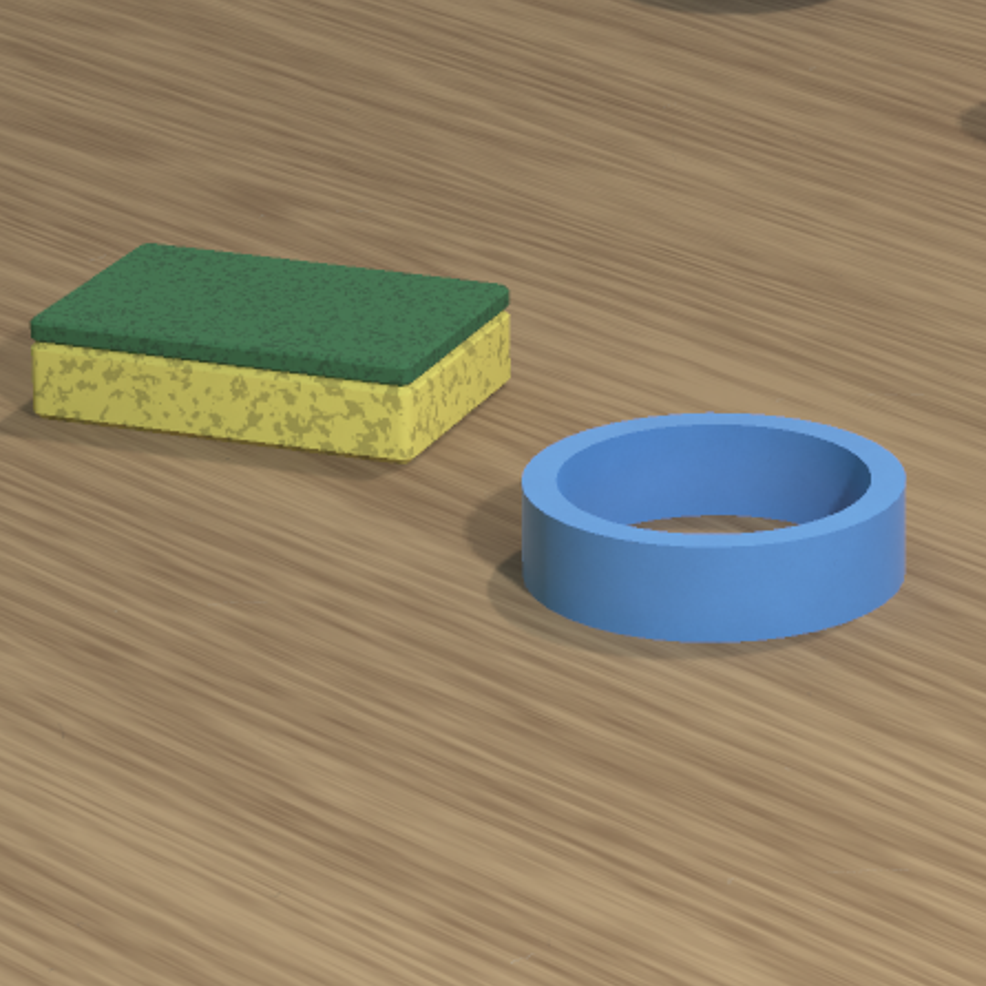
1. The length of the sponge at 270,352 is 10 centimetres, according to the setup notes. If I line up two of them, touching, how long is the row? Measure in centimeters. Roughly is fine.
20 centimetres
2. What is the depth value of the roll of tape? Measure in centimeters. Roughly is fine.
approx. 115 centimetres
